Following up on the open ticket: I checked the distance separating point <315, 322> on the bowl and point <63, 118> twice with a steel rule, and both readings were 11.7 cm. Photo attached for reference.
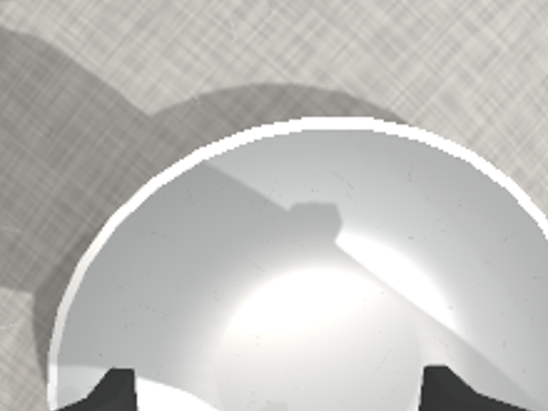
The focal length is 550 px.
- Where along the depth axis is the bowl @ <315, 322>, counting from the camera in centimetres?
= 19.7
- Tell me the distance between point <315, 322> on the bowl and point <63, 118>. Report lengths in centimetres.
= 11.7
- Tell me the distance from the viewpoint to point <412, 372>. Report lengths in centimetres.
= 20.2
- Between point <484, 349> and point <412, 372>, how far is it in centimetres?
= 3
